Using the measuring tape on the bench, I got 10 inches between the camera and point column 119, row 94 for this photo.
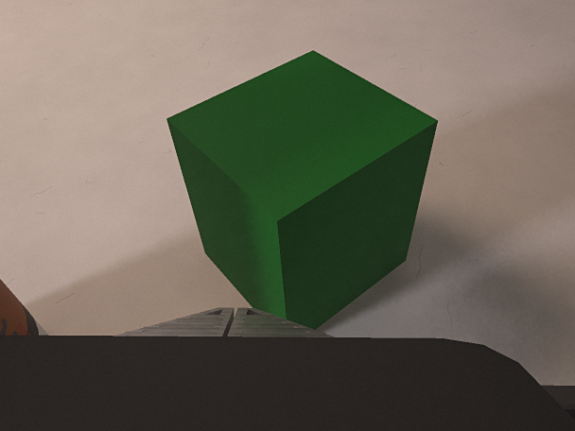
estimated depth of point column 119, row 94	10 inches
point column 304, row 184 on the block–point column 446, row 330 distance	3 inches
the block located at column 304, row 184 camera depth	4 inches
